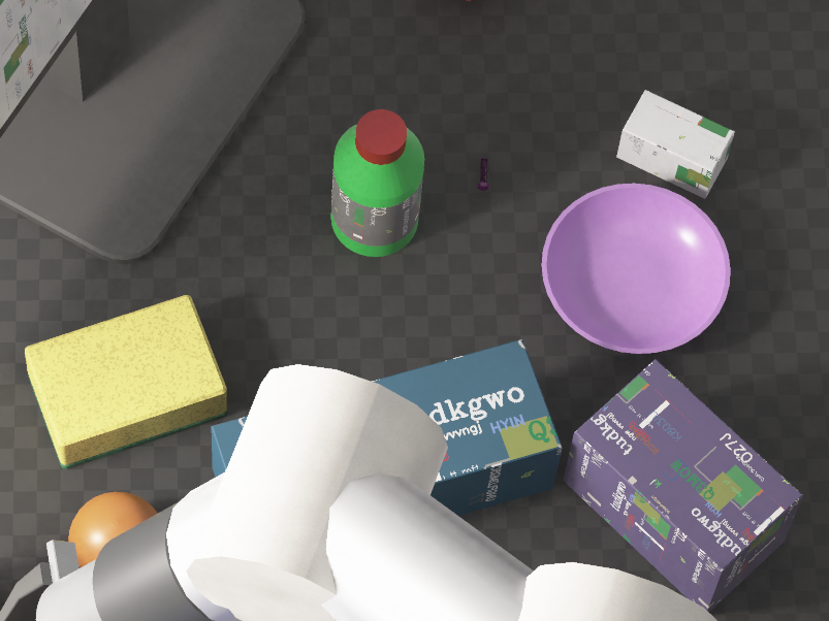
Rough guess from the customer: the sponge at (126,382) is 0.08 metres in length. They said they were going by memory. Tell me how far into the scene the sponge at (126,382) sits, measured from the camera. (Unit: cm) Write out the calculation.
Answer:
Actual span ≈ 10.7 cm
Edges: (40, 410), (212, 352)
Apparent span = √((212 − 40)² + (410 − 352)²) = 182 px
Focal length ≈ 3350 px
Depth = focal length × actual span / apparent span = 3350 × 10.7 / 182 = 197.0 cm
